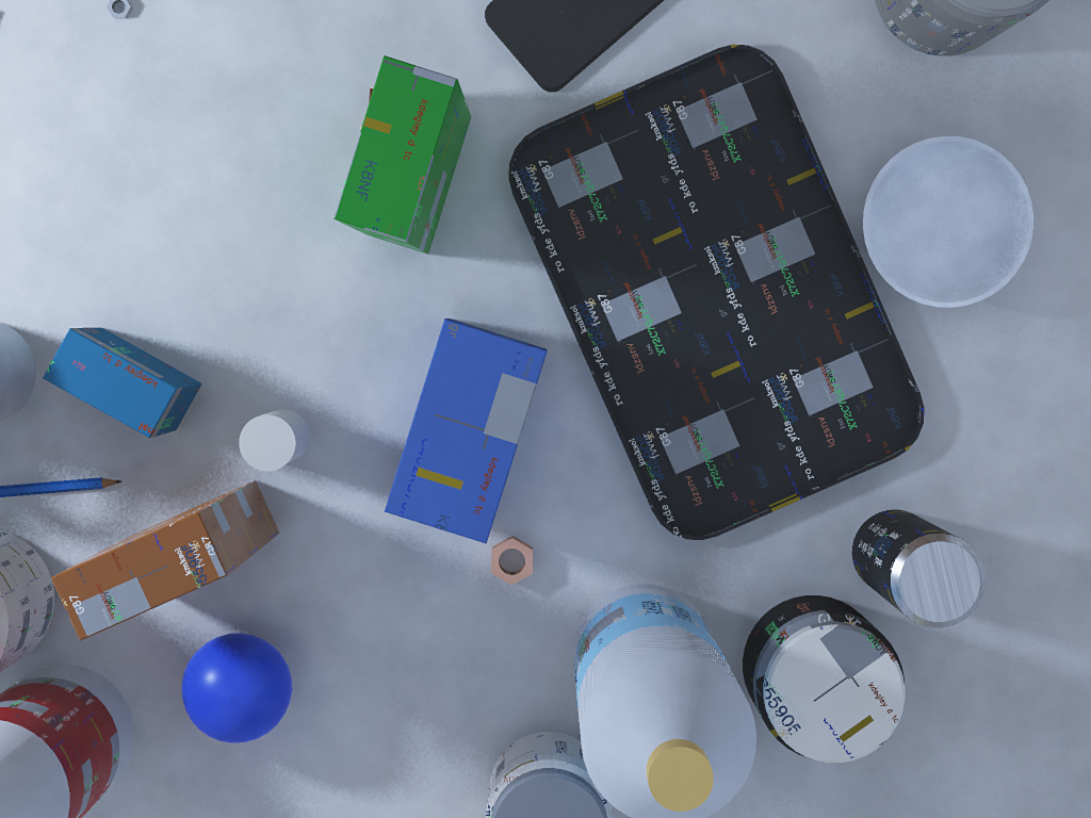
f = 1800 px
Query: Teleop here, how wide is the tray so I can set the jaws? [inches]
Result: 7.2
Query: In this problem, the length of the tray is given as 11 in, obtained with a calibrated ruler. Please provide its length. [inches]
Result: 11
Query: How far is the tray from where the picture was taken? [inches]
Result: 44.4
